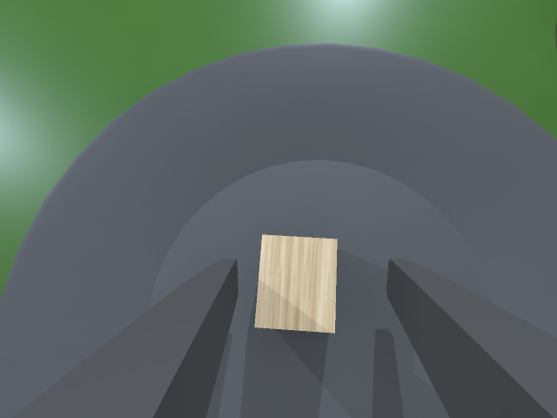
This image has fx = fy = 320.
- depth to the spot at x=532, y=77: 173 mm
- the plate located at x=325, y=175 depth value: 160 mm
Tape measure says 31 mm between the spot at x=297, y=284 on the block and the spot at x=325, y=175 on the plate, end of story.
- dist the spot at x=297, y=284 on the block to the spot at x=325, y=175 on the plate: 31 mm
